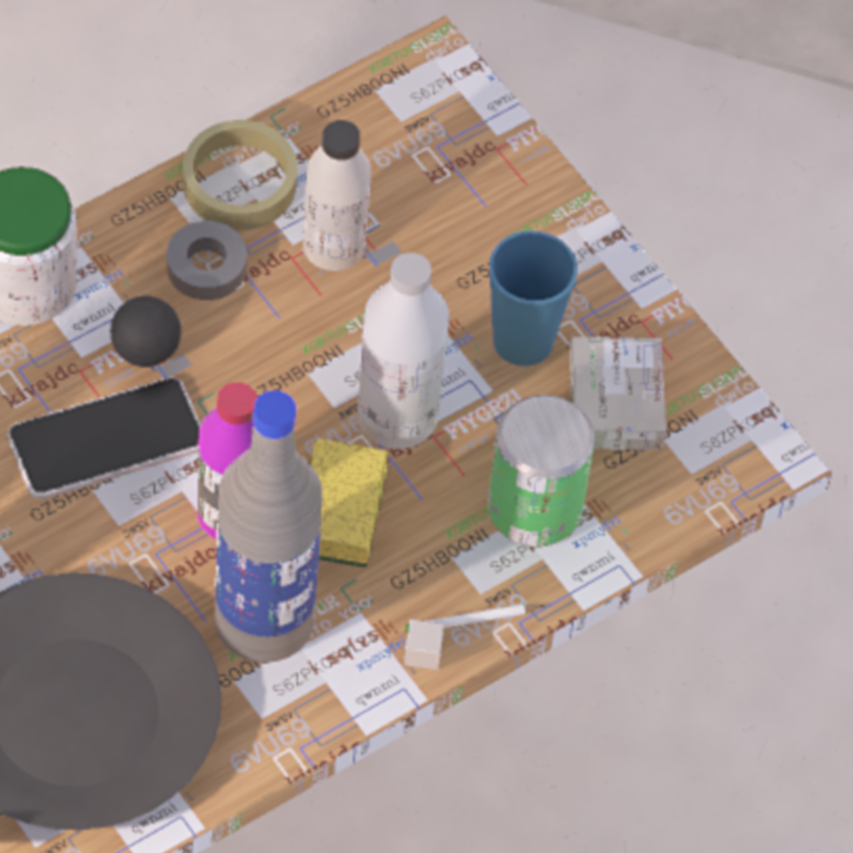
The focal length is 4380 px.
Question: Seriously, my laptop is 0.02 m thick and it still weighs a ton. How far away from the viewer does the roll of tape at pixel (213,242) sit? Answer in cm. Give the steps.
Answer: Real span: about 6.2 cm
Opposite edges: (167, 260), (244, 260)
Apparent span = 244 - 167 = 77 px
Distance = focal length * real span / apparent span = 4380 * 6.2 / 77 = 352.7 cm
